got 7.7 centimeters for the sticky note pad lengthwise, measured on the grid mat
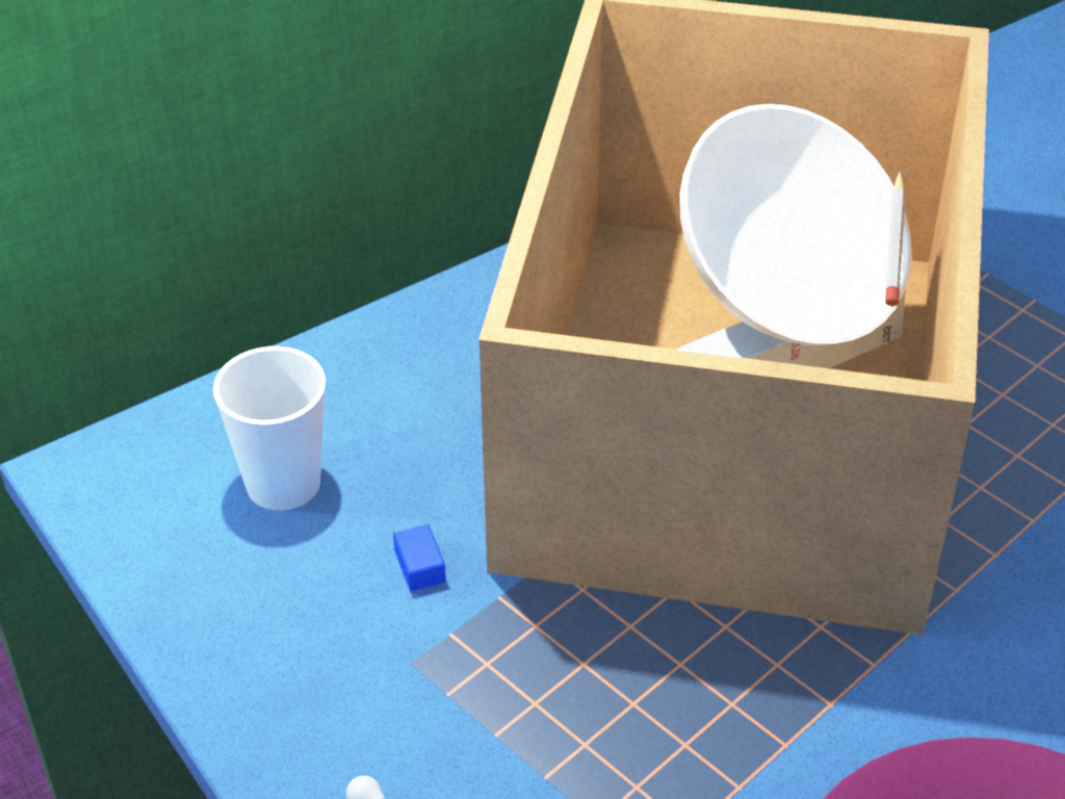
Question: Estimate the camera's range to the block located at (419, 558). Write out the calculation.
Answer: Real span ≈ 4.3 cm
Endpoints: (409, 529), (430, 585)
Apparent span = √((430 − 409)² + (585 − 529)²) = 60 px
Focal length ≈ 1900 px
Depth = focal length × real span ÷ apparent span = 1900 × 4.3 ÷ 60 = 136.2 cm
